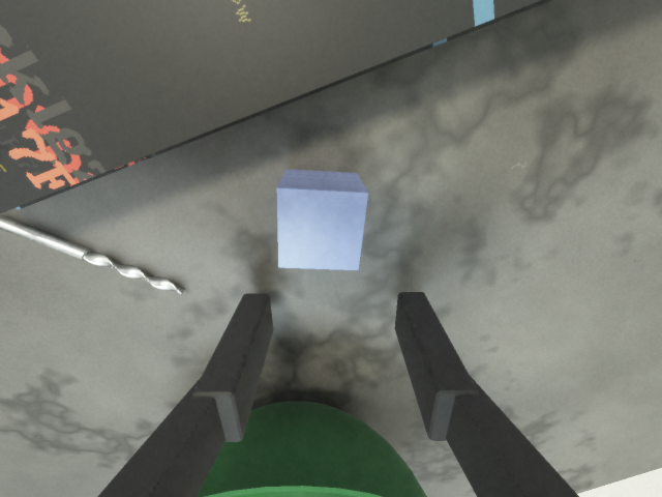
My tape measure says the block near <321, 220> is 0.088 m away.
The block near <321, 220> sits 0.088 m from the camera.
